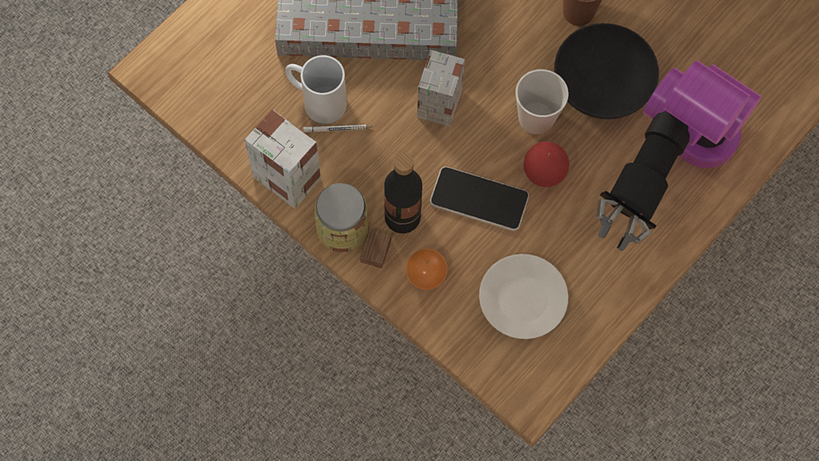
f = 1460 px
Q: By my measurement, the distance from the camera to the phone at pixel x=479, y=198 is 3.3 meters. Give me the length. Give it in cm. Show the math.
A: Depth = 330.0 cm (from the question)
Edge pixels: (435, 185), (524, 212)
Size in pixels = sqrt((524 - 435)^2 + (212 - 185)^2) = 93 px
True size = depth * size in pixels / focal length = 330.0 * 93 / 1460 = 21.0 cm
